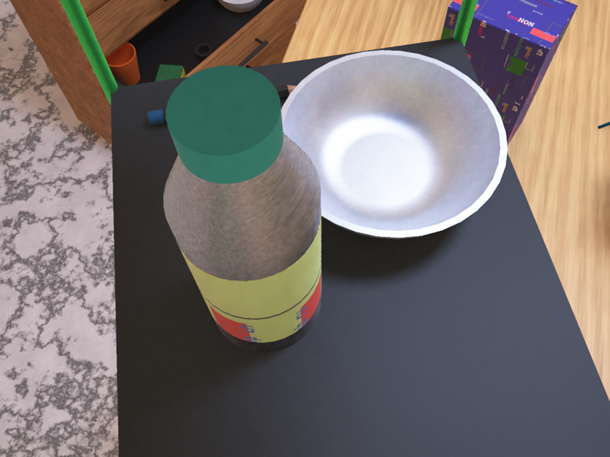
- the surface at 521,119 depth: 66.8 centimeters
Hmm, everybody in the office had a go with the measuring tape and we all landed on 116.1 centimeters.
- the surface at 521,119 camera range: 116.1 centimeters
